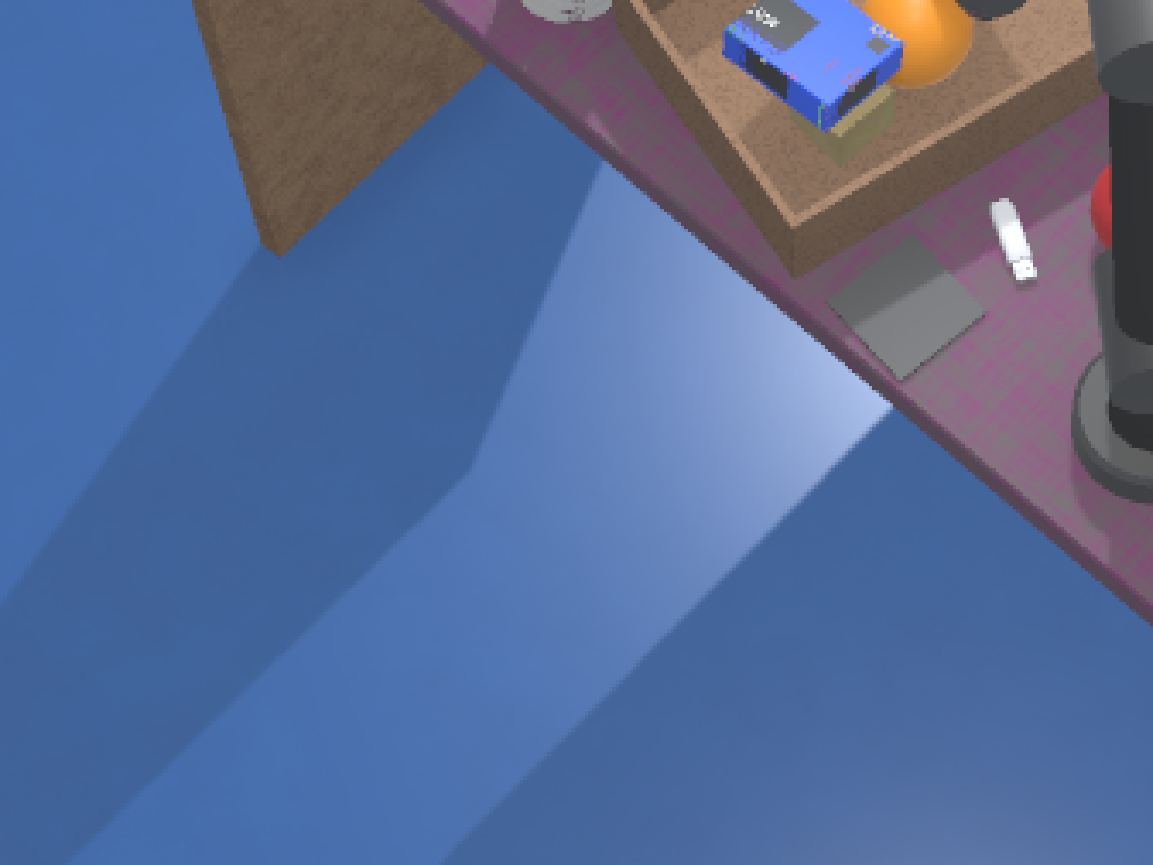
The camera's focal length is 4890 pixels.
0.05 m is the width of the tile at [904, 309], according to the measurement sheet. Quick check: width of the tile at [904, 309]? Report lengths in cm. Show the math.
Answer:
True span ~ 5.0 cm (as stated)
So the width is 5.0 cm.
